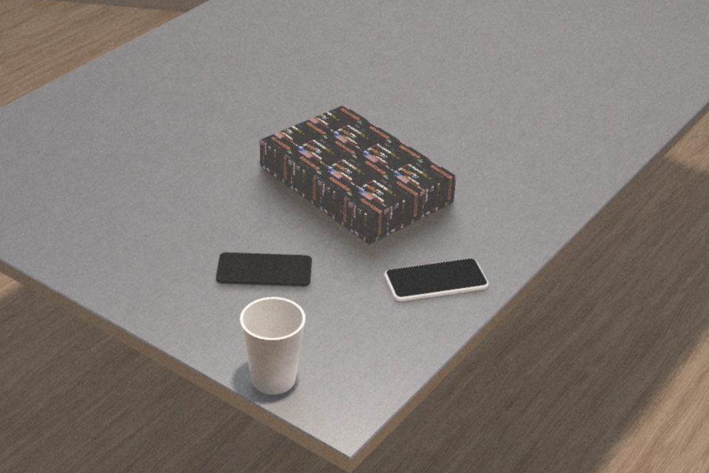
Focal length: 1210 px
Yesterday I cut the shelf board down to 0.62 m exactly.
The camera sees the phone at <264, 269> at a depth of 1.86 m.
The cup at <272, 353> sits 1.59 m from the camera.
